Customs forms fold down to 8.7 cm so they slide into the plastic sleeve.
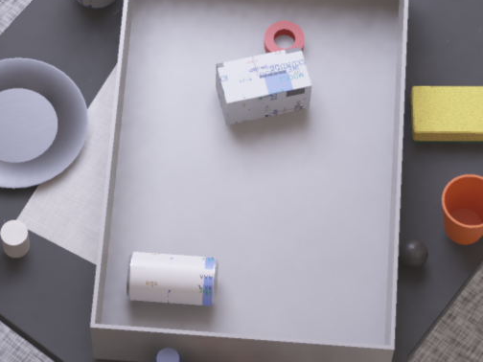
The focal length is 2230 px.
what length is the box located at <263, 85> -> 13 cm.
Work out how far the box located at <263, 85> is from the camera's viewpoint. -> 315 cm.
